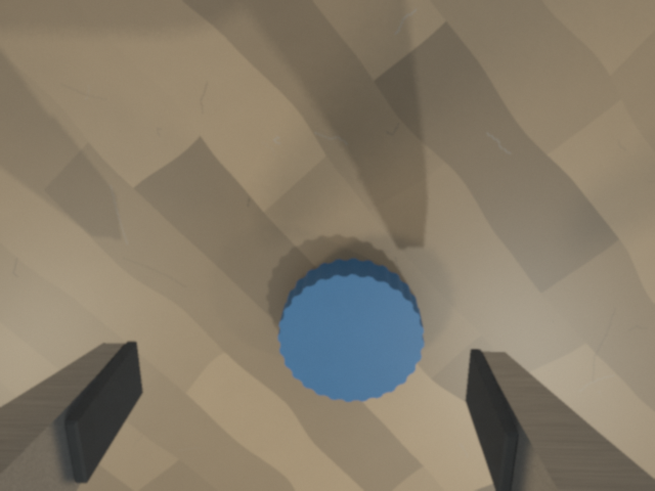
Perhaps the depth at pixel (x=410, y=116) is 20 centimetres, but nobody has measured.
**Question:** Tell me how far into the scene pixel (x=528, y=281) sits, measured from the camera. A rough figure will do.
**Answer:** about 16 centimetres

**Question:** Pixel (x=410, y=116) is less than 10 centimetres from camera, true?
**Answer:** nope

